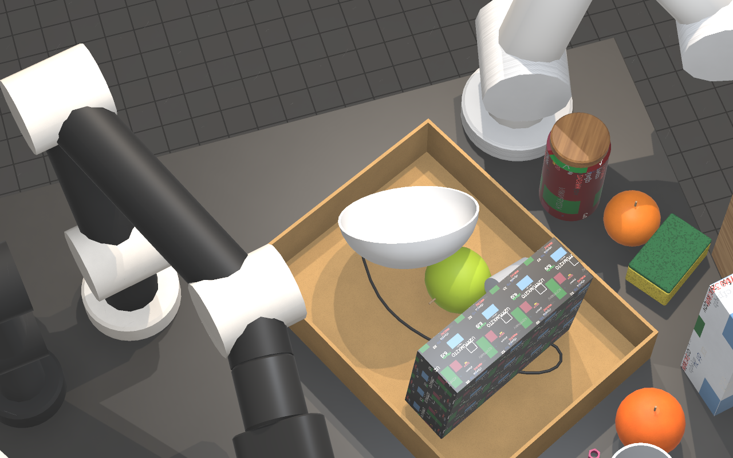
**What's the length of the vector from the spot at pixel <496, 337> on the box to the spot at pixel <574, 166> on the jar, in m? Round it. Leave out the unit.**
0.3

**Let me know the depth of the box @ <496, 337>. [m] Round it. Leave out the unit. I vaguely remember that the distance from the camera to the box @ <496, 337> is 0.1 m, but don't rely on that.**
2

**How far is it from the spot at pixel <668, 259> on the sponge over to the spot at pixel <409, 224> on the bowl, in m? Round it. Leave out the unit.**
0.3

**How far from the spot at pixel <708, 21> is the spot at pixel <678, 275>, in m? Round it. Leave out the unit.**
0.3

